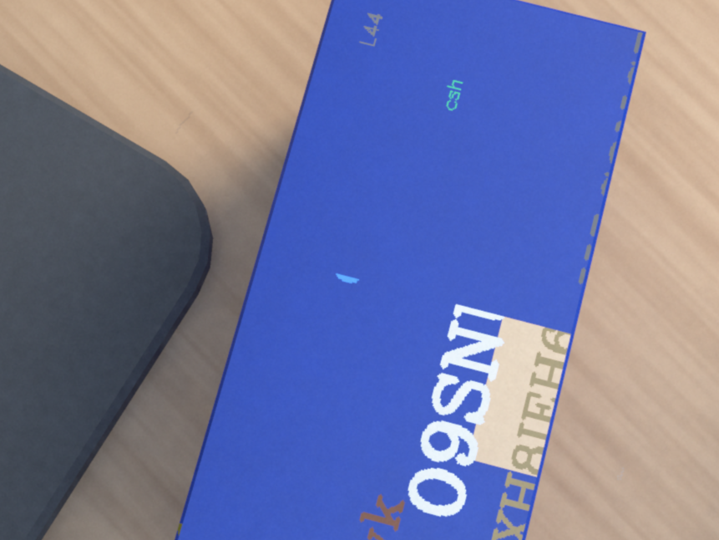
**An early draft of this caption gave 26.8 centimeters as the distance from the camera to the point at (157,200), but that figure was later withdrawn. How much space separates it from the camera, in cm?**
36.4

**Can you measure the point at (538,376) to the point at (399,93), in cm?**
6.7

